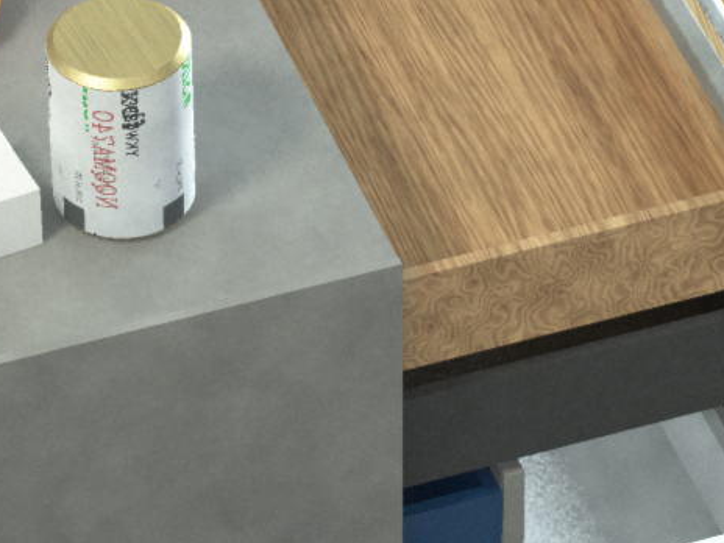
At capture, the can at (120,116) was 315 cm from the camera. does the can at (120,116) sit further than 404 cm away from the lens No
